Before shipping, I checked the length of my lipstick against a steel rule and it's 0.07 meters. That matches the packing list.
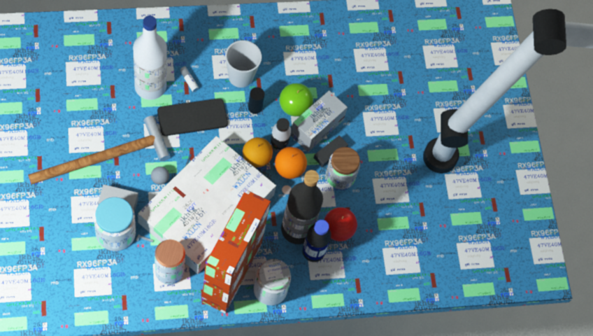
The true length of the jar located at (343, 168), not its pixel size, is 0.11 meters.
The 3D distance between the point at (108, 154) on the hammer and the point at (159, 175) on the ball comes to 0.13 meters.
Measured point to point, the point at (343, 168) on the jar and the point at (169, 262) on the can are 0.46 meters apart.
